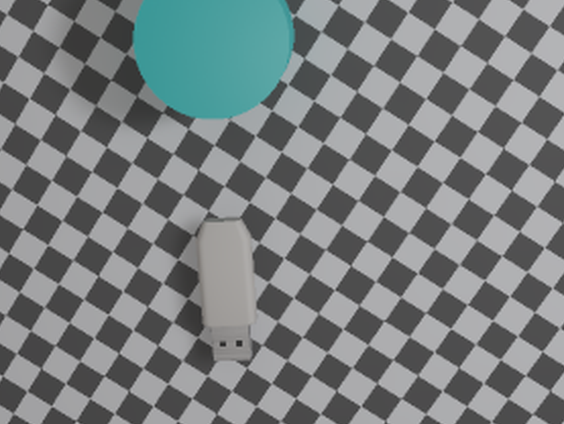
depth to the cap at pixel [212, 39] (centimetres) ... 33
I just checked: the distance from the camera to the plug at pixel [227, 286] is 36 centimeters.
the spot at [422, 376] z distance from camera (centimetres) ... 37
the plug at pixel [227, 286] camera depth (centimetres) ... 36
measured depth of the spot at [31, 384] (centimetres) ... 38
